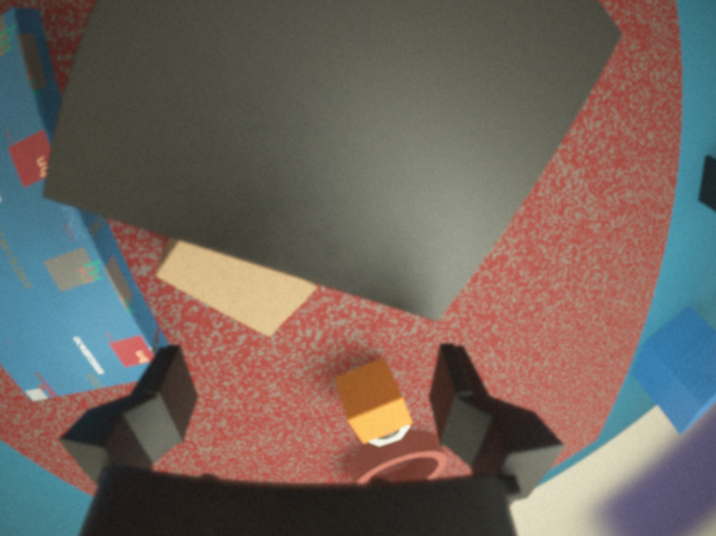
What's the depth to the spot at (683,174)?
1.342 m.
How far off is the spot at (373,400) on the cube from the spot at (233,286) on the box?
0.118 m.
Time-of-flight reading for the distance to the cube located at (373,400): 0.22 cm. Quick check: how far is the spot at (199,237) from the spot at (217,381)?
0.167 m.
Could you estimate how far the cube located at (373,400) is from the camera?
That 0.22 cm doesn't fit this picture. I'd estimate 0.223 m.
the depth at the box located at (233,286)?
0.158 m.
